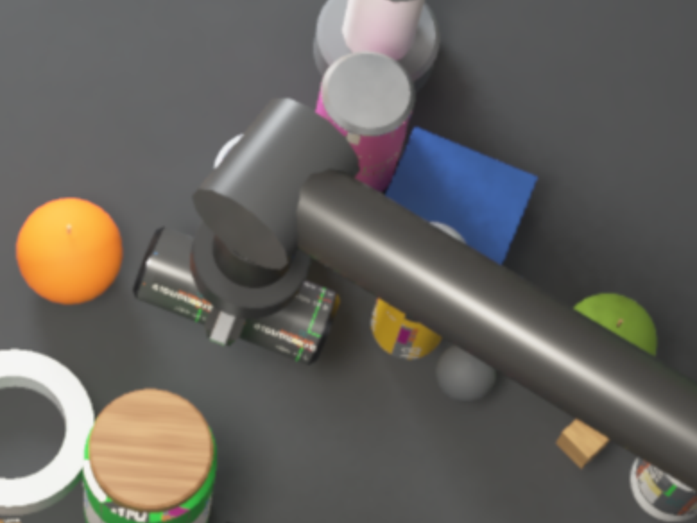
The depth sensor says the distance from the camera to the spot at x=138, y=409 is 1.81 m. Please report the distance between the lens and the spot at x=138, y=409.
1.81 m
